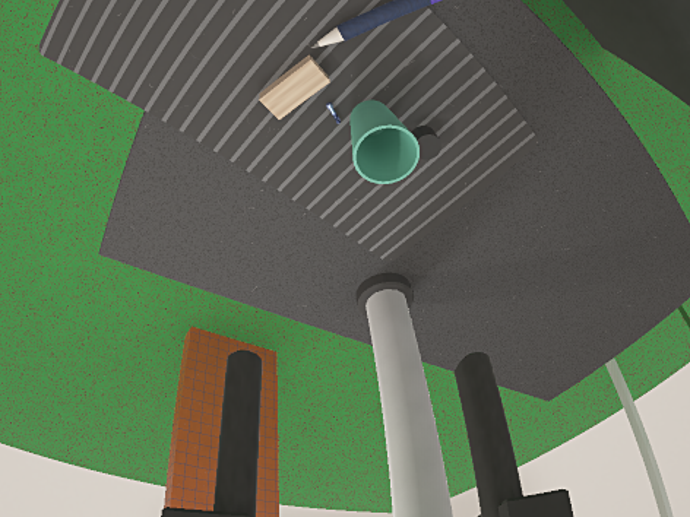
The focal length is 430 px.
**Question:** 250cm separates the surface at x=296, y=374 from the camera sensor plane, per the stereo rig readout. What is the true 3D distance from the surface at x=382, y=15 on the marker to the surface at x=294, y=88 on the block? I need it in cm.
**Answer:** 11.9

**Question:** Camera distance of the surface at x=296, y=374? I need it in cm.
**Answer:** 250

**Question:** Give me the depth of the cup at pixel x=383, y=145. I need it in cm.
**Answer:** 47.8

